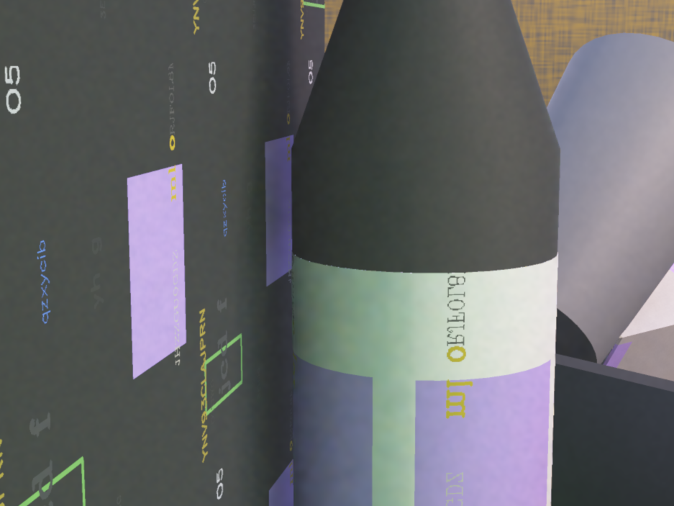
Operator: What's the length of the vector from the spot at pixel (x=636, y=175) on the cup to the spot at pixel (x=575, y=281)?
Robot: Approx. 4.5 cm.
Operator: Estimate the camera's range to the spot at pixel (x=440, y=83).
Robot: Approx. 24.5 cm.
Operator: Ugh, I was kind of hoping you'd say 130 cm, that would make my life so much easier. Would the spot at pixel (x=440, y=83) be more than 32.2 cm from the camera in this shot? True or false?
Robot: False.
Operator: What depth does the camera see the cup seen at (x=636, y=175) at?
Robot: Approx. 40.9 cm.
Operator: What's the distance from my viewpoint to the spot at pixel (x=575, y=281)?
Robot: Approx. 39.4 cm.
